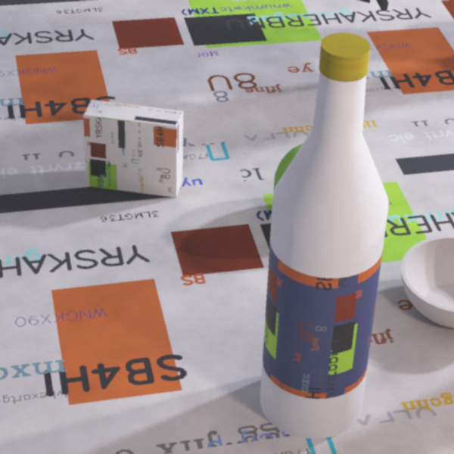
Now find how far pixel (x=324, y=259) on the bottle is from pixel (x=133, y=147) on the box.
13.7 inches
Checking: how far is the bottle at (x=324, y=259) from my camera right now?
32.6 inches
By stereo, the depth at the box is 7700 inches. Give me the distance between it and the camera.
That 7700 inches doesn't fit this picture. I'd estimate 44.2 inches.
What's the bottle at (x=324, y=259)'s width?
2.9 inches
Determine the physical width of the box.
3.3 inches
